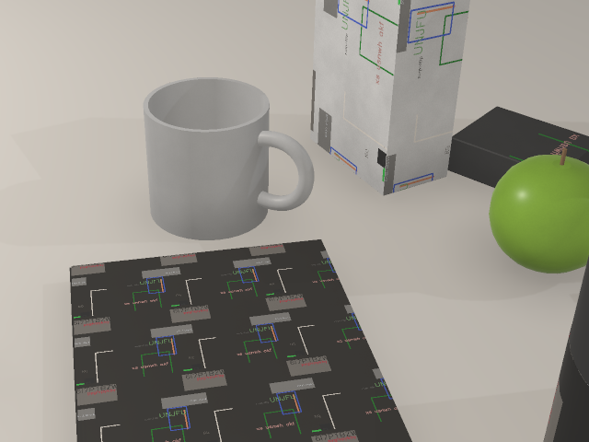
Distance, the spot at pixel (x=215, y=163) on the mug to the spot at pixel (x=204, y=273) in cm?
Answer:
7 centimetres.
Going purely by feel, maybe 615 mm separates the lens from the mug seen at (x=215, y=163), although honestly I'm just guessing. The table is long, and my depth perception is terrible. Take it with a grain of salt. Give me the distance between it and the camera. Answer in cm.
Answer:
56.2 centimetres.
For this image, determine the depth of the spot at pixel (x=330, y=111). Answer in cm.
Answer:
67.4 centimetres.
